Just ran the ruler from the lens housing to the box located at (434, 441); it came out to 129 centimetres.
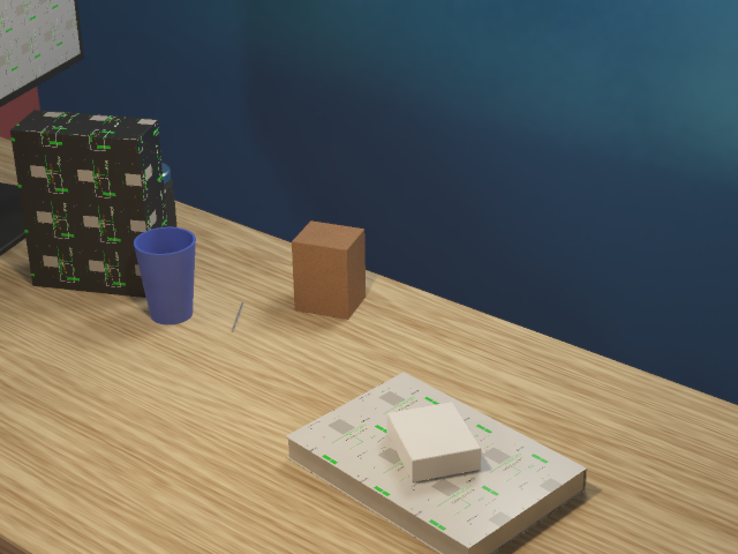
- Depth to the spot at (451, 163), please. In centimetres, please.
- Approximately 195 centimetres
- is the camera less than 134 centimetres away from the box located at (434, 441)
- Yes
